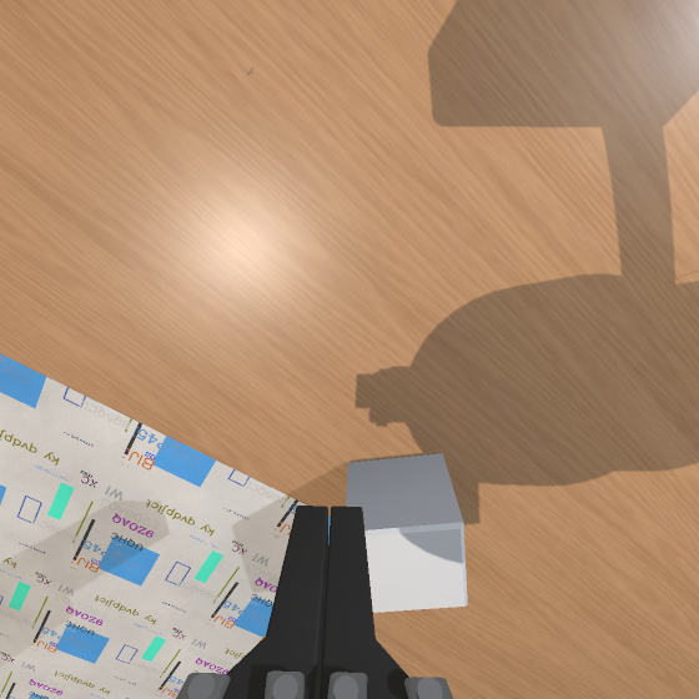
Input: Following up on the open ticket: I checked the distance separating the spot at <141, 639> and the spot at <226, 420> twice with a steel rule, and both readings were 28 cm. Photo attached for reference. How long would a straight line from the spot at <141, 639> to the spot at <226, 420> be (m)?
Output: 0.28 m
